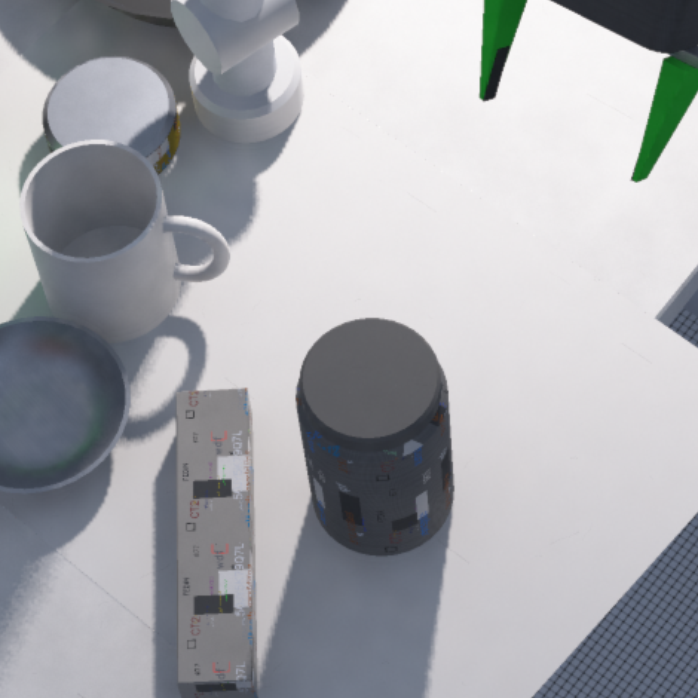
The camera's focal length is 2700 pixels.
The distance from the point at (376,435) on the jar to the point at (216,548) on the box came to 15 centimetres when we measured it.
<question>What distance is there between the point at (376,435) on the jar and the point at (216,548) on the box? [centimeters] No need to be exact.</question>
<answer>15 centimetres</answer>
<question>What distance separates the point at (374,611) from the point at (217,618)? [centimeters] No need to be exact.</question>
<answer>10 centimetres</answer>
